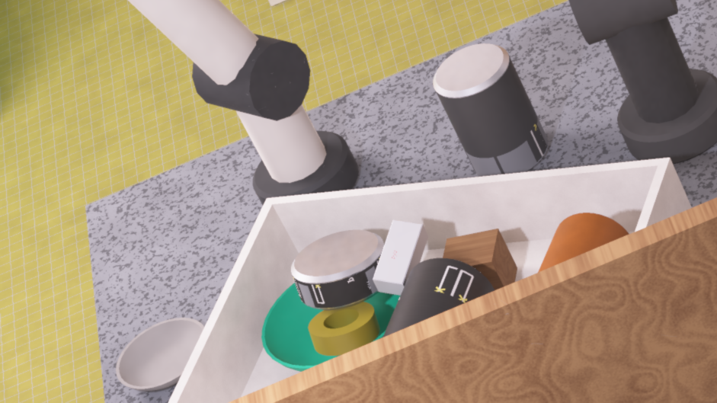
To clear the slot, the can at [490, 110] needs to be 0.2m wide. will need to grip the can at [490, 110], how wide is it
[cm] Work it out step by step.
Distance from the camera: about 270.2 cm
Opposite edges: (454, 129), (527, 95)
Size in pixels = sqrt((527 - 454)^2 + (129 - 95)^2) = 81 px
Focal length: about 2980 px
Physical size = distance from the camera * size in pixels / focal length = 270.2 * 81 / 2980 = 7.3 cm
